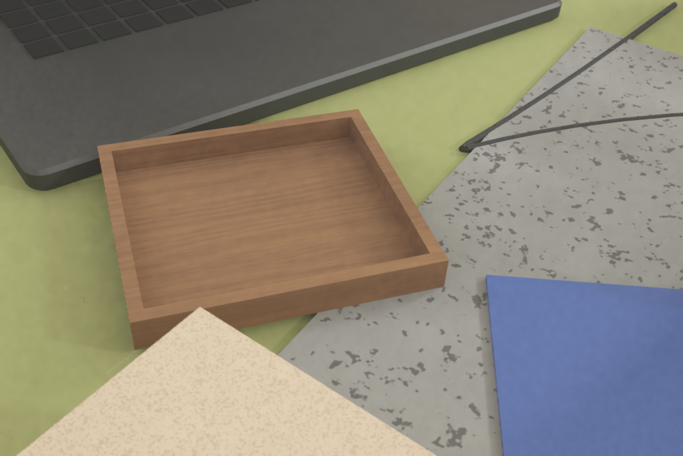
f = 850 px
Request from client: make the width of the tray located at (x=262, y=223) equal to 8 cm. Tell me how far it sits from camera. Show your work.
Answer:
Actual size: about 12.2 cm
Opposite edges: (115, 248), (409, 194)
Apparent size = sqrt((409 - 115)^2 + (248 - 194)^2) = 299 px
Distance = focal length * actual size / apparent size = 850 * 12.2 / 299 = 34.7 cm
